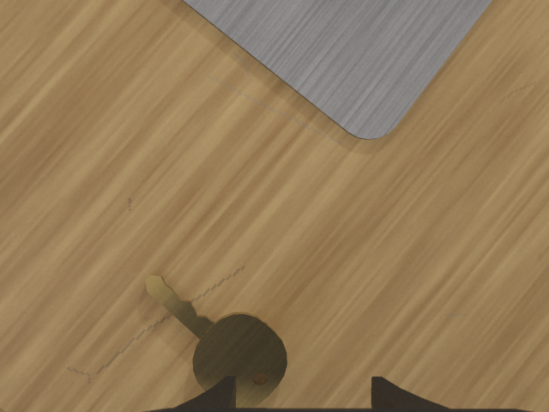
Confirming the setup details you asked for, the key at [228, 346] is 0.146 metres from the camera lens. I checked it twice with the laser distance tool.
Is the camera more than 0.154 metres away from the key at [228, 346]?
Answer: No
